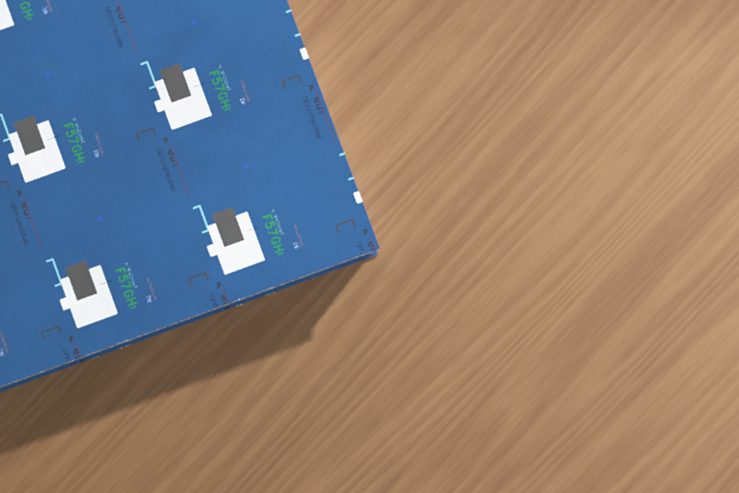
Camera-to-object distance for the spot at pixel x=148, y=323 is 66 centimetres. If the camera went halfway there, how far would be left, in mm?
330 mm
